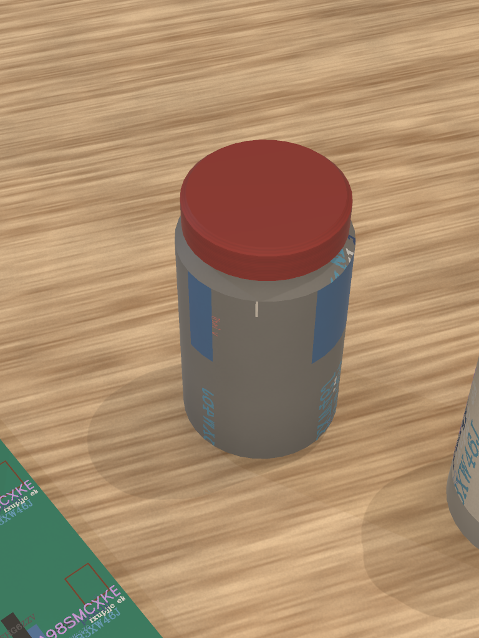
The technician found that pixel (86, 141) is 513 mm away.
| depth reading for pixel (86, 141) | 513 mm. |
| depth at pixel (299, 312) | 334 mm. |
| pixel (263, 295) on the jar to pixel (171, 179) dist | 181 mm. |
